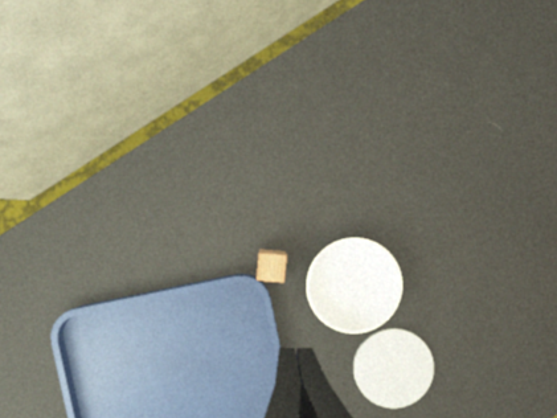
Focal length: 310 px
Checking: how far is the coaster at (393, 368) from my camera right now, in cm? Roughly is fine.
37

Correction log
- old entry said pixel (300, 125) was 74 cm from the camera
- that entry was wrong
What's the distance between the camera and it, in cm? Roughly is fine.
38

